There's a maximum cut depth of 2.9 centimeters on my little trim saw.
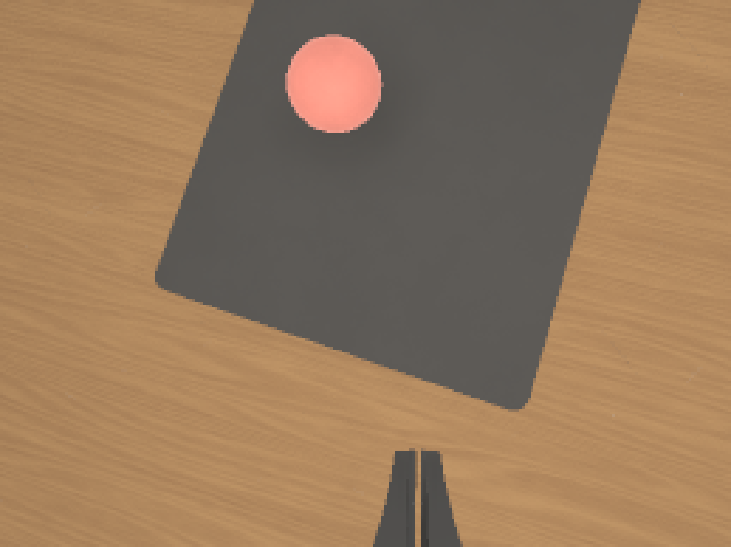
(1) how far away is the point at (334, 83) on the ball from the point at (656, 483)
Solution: The 3D distance between the point at (334, 83) on the ball and the point at (656, 483) comes to 34 centimeters.
